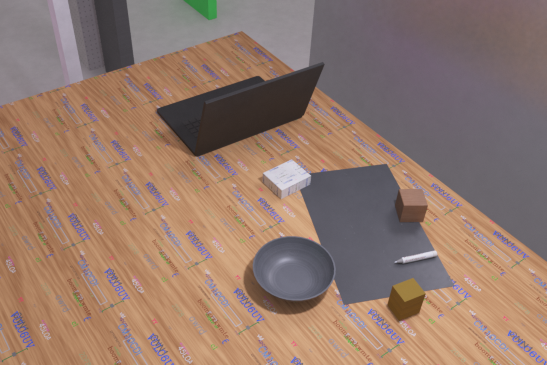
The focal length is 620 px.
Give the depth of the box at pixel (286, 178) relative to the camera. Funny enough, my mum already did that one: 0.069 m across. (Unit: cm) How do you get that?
Actual span: about 6.9 cm (given)
Edges: (268, 187), (304, 170)
Apparent span = sqrt((304 - 268)^2 + (187 - 170)^2) = 40 px
Distance from the camera = focal length * actual span / apparent span = 620 * 6.9 / 40 = 107.0 cm
